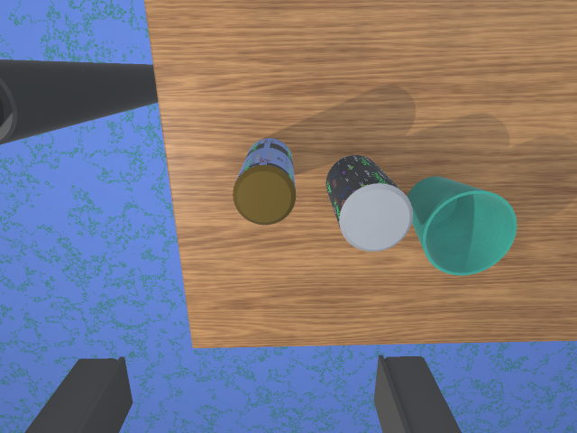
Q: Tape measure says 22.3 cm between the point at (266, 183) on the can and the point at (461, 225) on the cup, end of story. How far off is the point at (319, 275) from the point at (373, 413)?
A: 115 cm.
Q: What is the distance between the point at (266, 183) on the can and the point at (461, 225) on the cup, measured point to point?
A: 22.3 cm.
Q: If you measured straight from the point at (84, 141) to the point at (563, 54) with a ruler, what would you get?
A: 100.2 cm.
